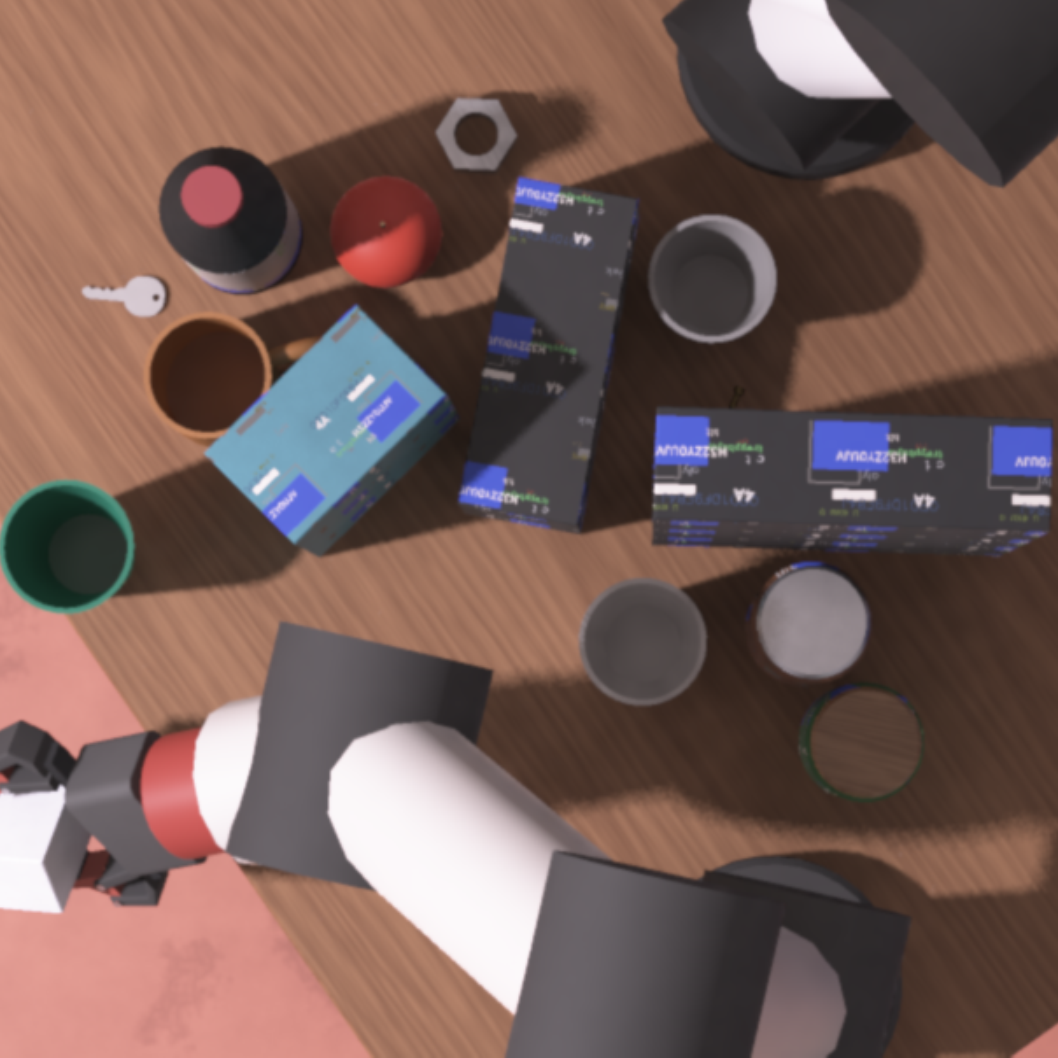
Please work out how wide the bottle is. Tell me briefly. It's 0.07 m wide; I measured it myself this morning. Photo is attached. 0.07 m
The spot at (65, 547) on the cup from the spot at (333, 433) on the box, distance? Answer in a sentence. It comes to 0.26 m.
